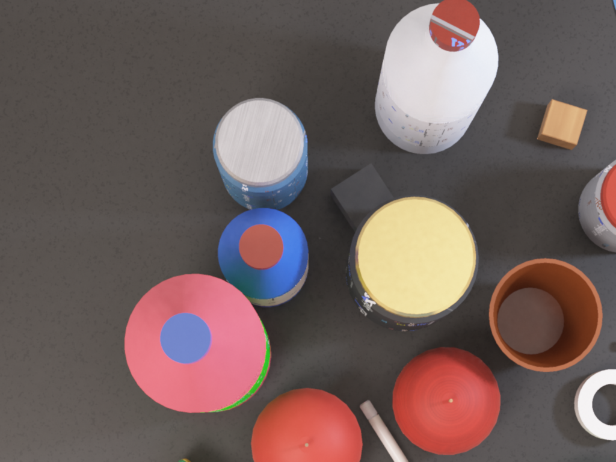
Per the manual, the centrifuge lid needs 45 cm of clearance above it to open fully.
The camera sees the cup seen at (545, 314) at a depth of 136.6 cm.
